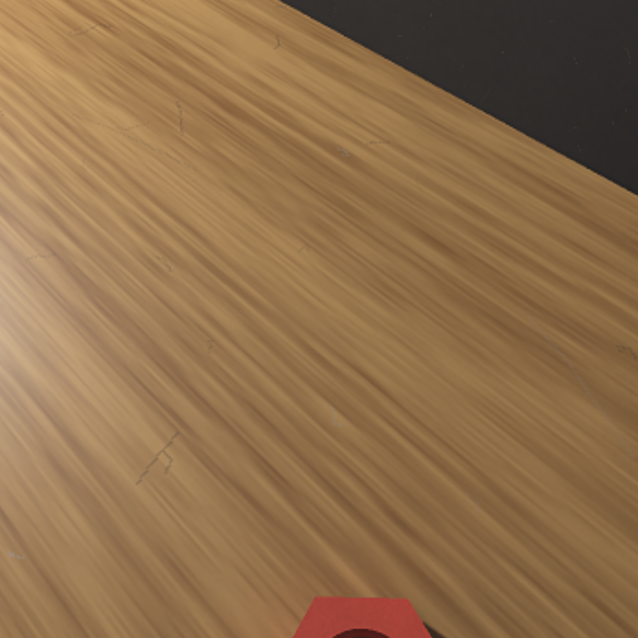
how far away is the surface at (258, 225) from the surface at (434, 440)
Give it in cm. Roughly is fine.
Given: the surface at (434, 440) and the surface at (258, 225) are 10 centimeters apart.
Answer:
10 centimeters
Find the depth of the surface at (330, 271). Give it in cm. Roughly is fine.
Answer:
25 centimeters
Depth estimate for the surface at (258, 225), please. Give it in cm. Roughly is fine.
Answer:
26 centimeters
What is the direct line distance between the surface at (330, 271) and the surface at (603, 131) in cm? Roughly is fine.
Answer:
43 centimeters
